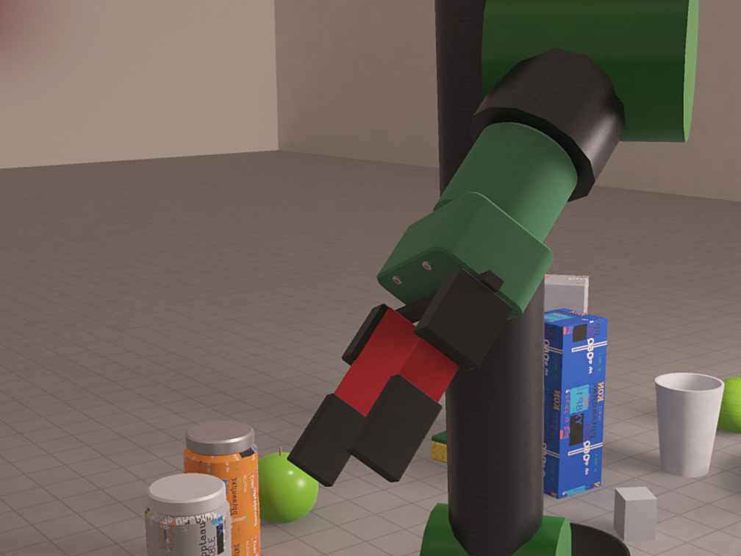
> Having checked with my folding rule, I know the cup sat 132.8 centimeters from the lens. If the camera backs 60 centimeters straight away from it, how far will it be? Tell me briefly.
That would be 192.8 centimeters.
